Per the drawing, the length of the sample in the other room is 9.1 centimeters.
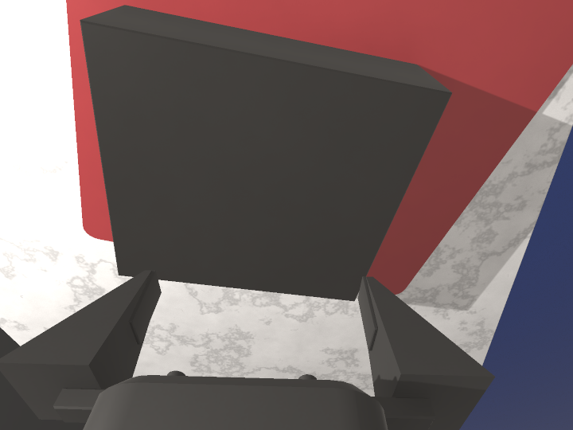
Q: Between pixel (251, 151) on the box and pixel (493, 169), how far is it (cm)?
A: 20.4
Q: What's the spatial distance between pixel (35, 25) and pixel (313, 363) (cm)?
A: 43.9
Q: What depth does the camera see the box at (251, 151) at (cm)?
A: 20
